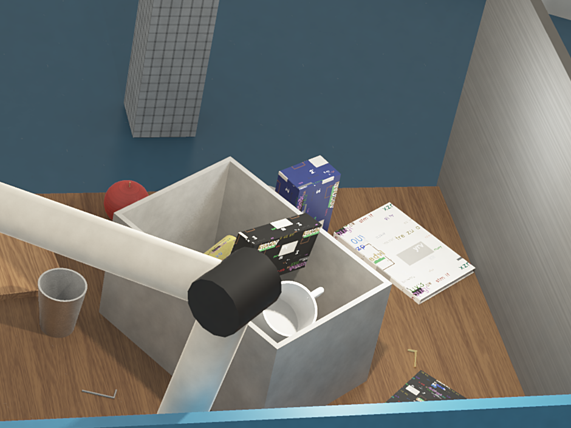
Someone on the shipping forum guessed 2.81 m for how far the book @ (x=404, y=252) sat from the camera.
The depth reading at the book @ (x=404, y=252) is 3.94 m.
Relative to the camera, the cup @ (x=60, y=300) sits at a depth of 3.58 m.
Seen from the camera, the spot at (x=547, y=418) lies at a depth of 3.18 m.
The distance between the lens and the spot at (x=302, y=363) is 3.48 m.
